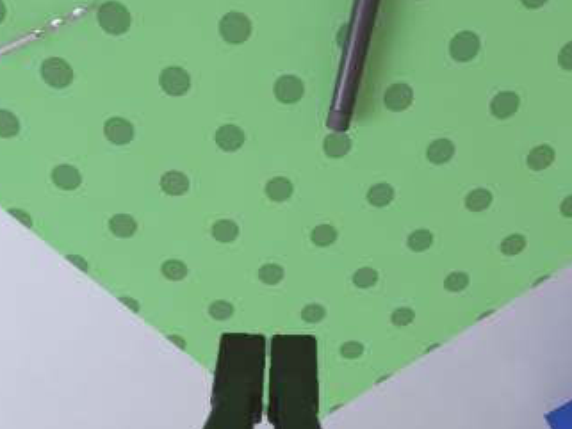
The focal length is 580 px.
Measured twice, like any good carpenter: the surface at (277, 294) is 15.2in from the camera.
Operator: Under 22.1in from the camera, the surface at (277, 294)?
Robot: Yes.
